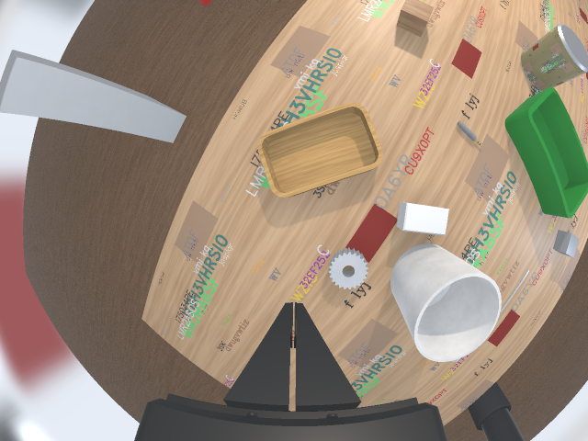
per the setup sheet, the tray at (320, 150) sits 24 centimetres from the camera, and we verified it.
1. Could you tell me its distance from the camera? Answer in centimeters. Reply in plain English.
24 centimetres from the camera.
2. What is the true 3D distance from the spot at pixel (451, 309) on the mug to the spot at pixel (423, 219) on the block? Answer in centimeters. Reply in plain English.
Straight line: 11 centimetres.
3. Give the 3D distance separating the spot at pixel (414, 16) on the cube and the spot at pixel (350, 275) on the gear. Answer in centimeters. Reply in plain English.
I get 31 centimetres.
